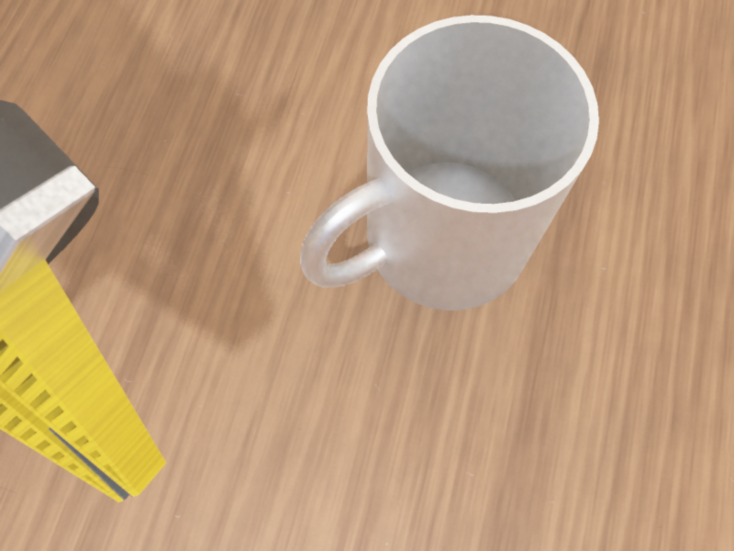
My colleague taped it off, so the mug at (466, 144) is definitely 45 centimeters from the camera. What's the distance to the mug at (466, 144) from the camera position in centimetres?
45 centimeters
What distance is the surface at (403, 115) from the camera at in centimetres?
39.8 centimeters
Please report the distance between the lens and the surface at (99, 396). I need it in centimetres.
21.8 centimeters
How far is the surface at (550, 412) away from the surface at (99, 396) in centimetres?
28.5 centimeters
